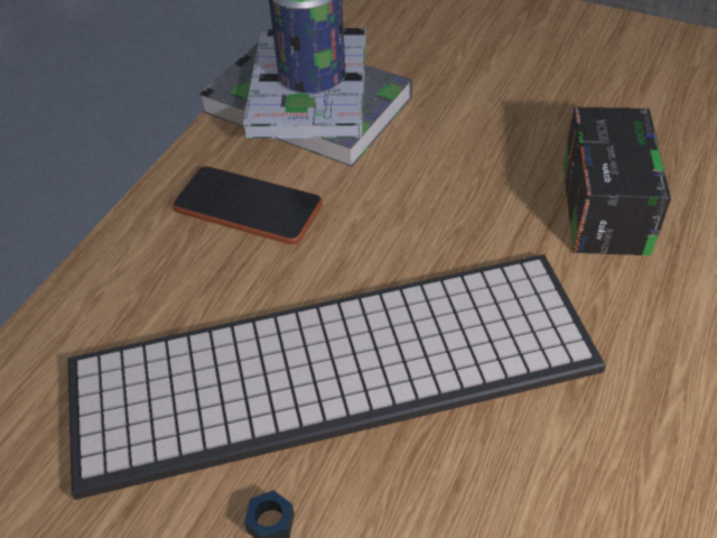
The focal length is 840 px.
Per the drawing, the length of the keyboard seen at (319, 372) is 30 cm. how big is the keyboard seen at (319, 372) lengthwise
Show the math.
Actual size = 30.0 cm (your figure)
No estimate is needed, so the answer is 30.0 cm.
